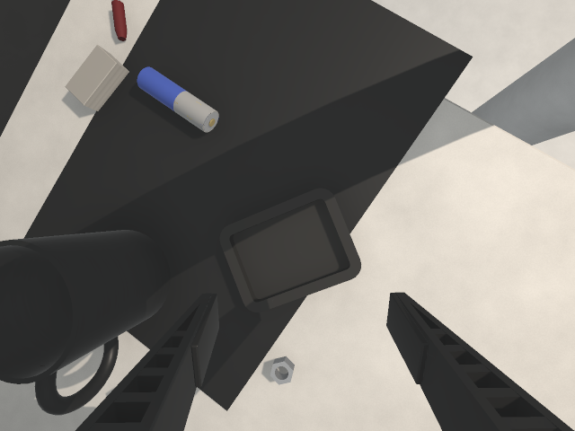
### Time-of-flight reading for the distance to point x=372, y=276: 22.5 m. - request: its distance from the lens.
I think there's been a mix-up: it looks like 22.5 centimetres, not 22.5 m.

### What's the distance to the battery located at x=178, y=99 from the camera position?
That's 22.5 centimetres.

